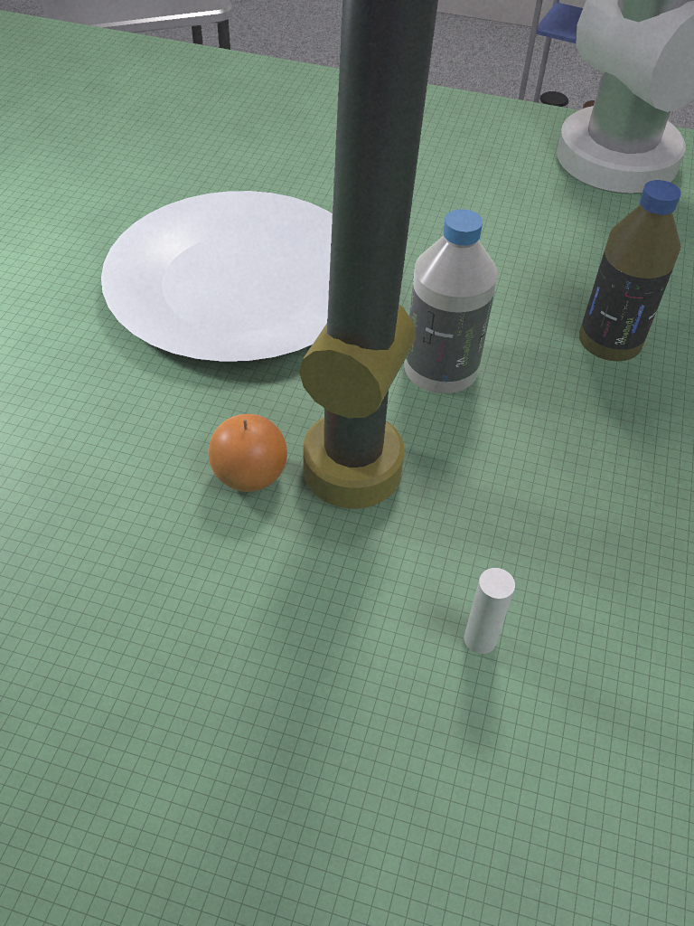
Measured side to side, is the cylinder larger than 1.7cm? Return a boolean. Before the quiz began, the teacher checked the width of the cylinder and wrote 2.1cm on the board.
true
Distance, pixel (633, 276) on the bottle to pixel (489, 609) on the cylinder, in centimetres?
32.7cm
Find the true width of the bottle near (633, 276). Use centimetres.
5.7cm
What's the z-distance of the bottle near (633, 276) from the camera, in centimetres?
71.9cm
